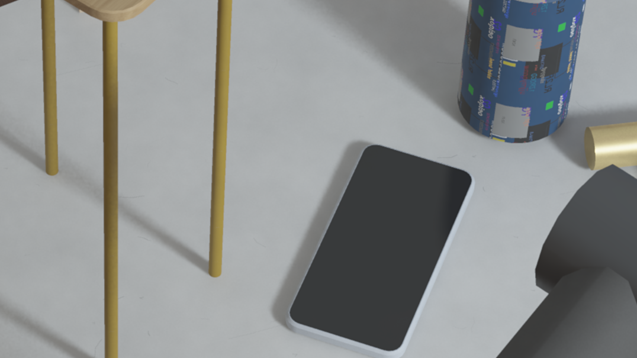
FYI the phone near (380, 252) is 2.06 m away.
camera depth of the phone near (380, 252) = 2.06 m
